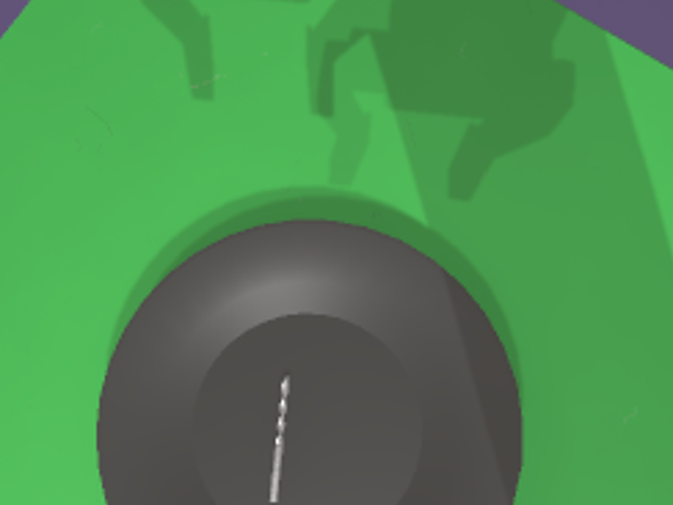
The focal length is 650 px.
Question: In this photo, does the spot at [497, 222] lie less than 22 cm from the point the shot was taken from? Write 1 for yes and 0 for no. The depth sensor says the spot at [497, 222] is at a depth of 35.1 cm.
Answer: 0

